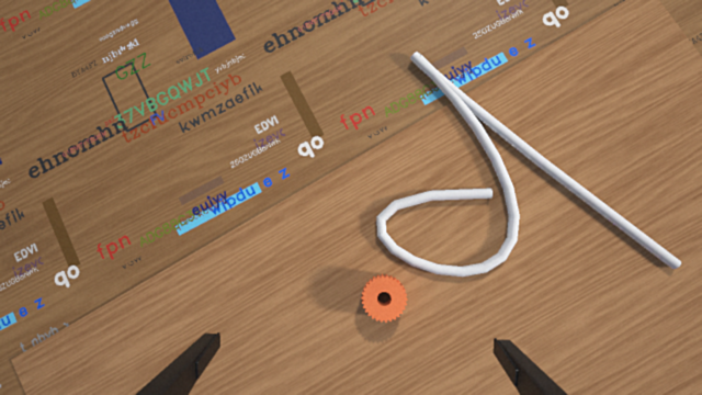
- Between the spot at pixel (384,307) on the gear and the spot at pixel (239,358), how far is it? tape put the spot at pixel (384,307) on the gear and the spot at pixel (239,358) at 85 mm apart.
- 85 mm
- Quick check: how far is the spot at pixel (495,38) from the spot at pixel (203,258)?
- 208 mm
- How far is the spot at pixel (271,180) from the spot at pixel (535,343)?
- 167 mm
